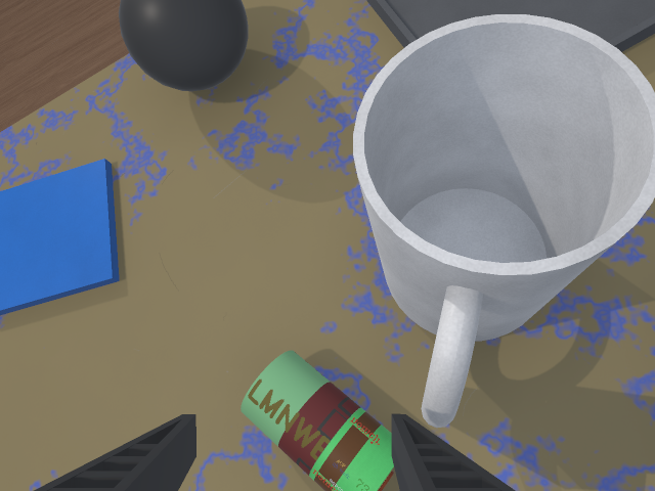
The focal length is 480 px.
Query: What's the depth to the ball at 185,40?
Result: 23.3 cm.
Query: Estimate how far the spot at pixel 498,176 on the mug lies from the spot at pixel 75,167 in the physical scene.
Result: 23.8 cm.
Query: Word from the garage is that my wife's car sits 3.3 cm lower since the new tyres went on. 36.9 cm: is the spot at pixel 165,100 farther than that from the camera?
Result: No.
